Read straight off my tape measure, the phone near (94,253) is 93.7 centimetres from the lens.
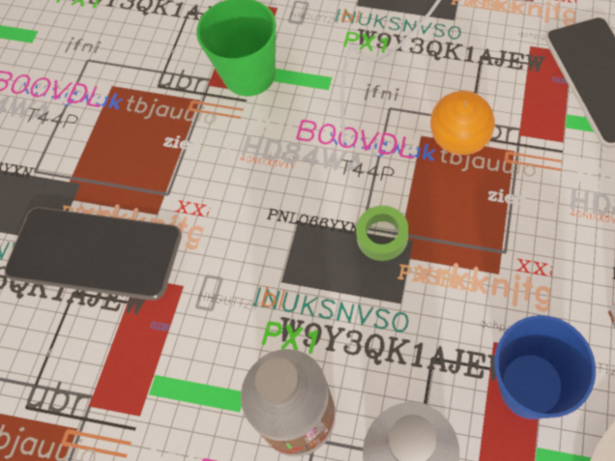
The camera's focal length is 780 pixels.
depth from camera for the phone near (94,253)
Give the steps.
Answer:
Depth = 93.7 cm (your figure)
No estimate is needed, so the answer is 93.7 cm.
